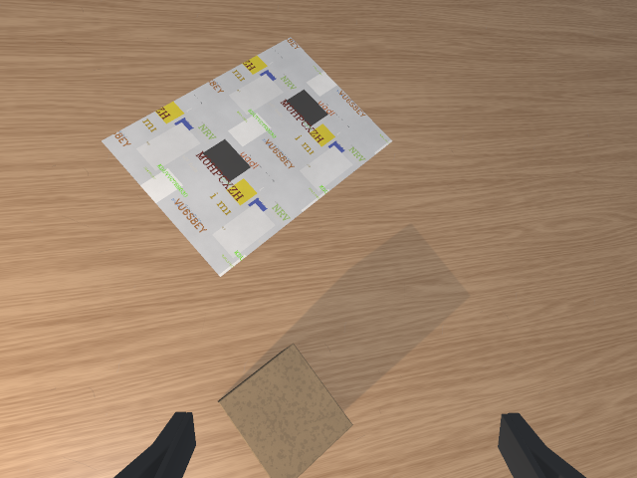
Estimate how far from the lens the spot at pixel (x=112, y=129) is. Around 48.9 cm.
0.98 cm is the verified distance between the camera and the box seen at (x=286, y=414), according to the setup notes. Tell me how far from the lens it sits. About 36 cm, going by the photo. Is 0.98 cm a typo?
